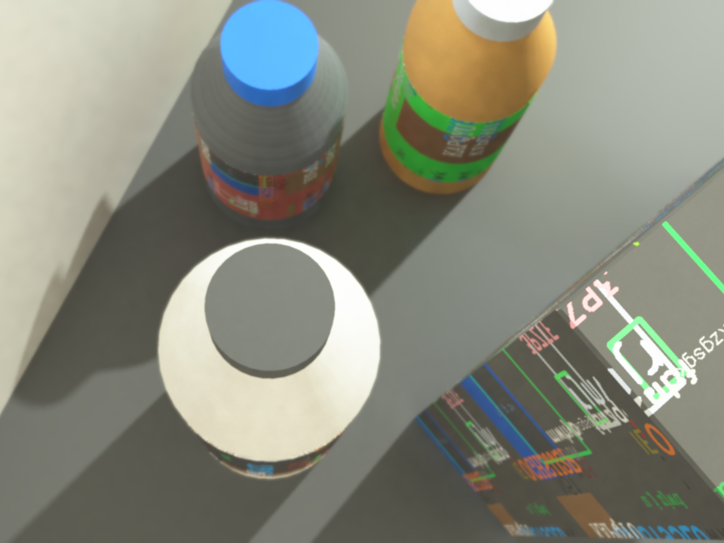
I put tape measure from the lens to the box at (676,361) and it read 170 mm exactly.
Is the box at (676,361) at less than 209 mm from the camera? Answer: yes
